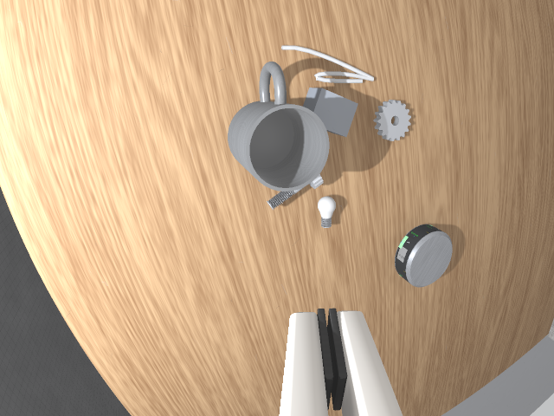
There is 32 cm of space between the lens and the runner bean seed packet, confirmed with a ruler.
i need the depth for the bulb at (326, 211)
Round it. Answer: 38 cm
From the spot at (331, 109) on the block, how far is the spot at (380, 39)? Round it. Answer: 12 cm
